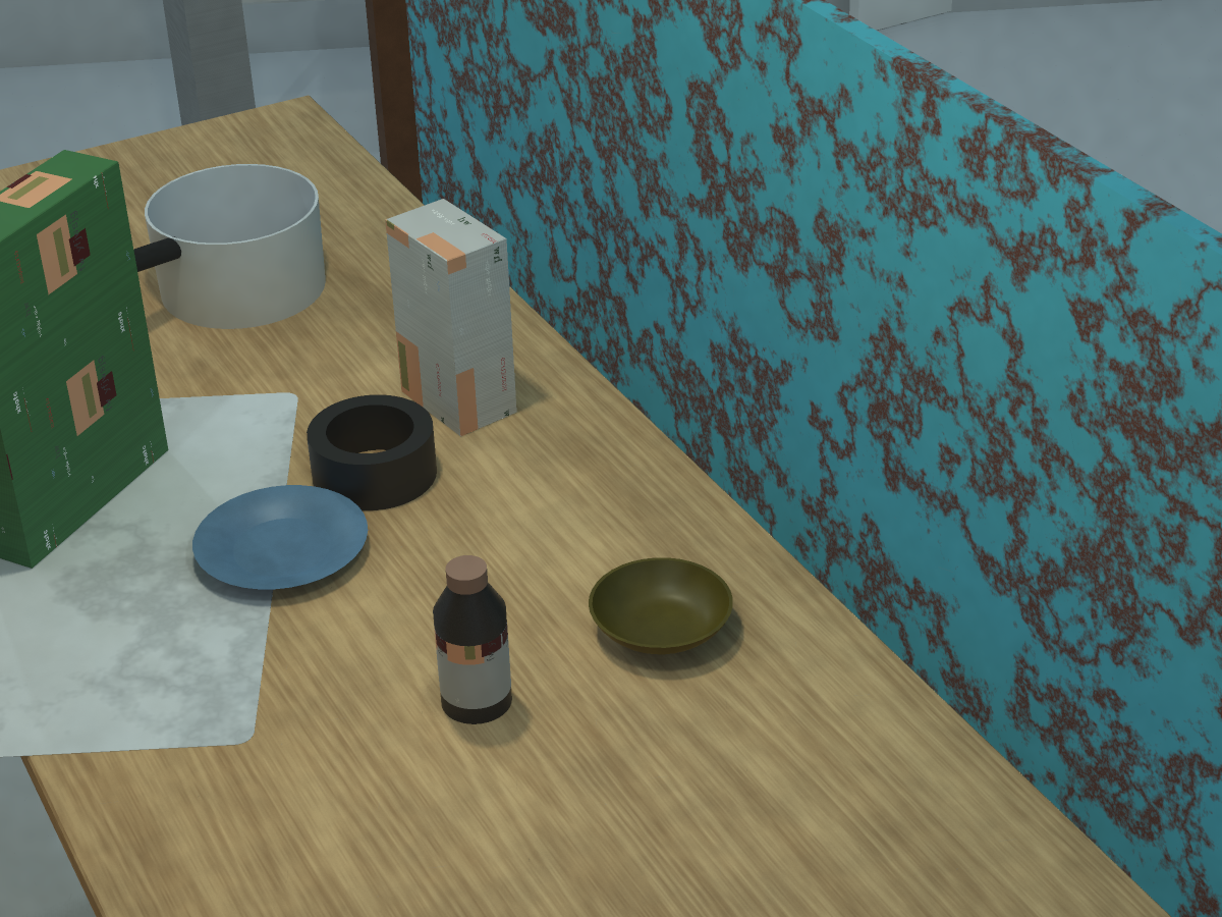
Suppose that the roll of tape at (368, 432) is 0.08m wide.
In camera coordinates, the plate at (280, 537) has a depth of 1.32m.
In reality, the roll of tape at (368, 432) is 0.08m wide.
